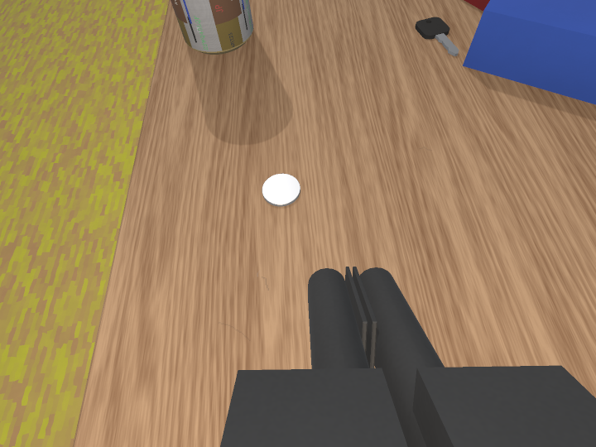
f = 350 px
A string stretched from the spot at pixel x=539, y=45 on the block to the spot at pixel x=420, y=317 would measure 17.5 cm.
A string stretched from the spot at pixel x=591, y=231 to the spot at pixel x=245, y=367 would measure 17.4 cm.
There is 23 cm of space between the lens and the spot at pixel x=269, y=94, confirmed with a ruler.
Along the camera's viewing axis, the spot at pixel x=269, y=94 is 23 cm out.
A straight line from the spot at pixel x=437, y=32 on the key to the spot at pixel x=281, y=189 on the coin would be 17.1 cm long.
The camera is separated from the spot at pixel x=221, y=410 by 13.7 cm.
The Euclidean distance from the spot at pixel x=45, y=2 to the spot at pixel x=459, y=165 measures 282.9 cm.
